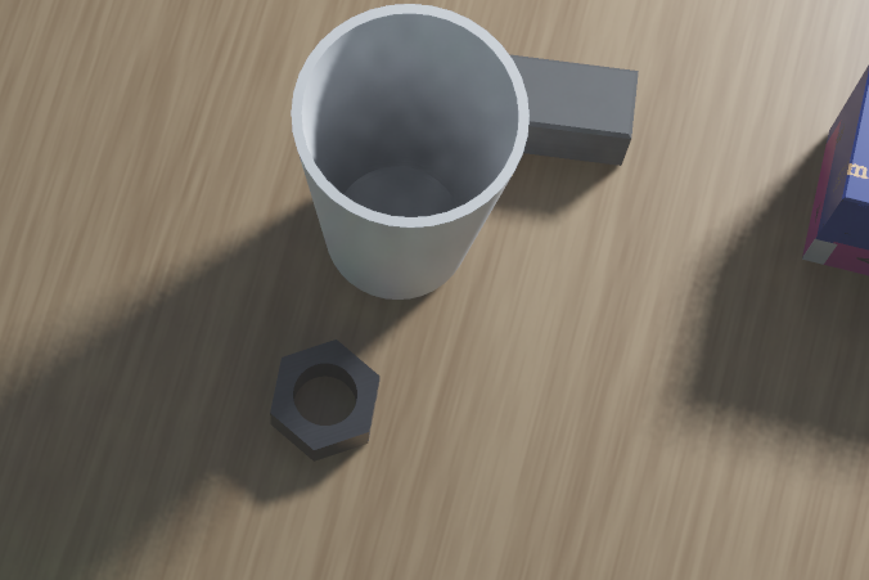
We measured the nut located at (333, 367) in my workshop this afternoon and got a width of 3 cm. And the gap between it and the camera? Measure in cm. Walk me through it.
Real size ~ 3.0 cm (your figure)
Opposite edges: (275, 390), (372, 410)
Size in pixels = sqrt((372 - 275)**2 + (410 - 390)**2) = 99 px
Focal length ~ 2410 px
Distance from the camera = focal length * real size / size in pixels = 2410 * 3.0 / 99 = 73.0 cm
